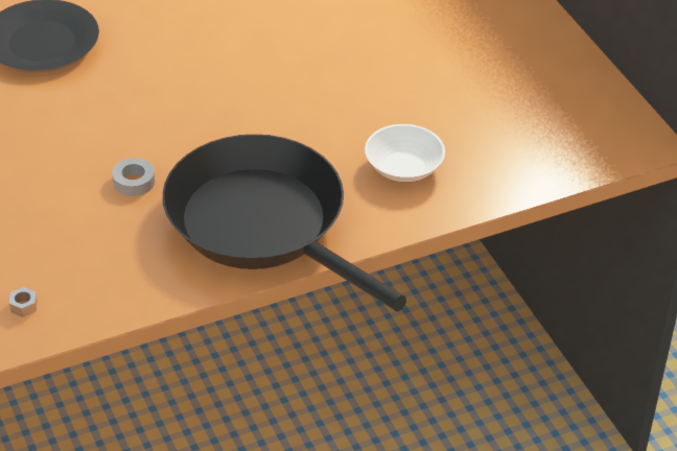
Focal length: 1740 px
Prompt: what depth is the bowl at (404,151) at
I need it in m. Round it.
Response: About 2.4 meters.

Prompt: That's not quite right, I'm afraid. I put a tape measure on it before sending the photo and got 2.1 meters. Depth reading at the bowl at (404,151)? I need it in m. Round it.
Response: 2.1 meters.

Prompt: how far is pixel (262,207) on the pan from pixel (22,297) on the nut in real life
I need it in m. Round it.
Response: It comes to 0.3 meters.

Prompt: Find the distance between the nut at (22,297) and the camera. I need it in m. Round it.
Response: 1.9 meters.

